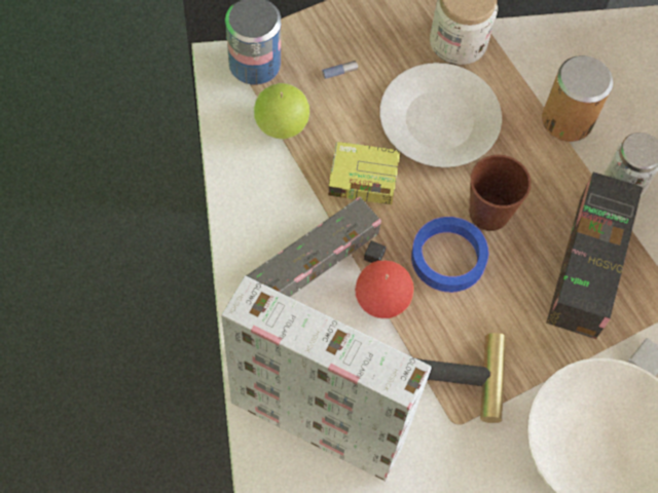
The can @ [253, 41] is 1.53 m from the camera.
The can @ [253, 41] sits 1.53 m from the camera.
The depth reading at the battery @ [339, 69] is 1.63 m.
